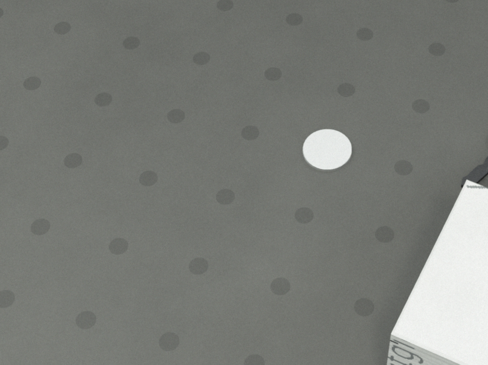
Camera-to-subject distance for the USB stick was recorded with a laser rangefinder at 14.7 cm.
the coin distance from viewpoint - 46.2 cm
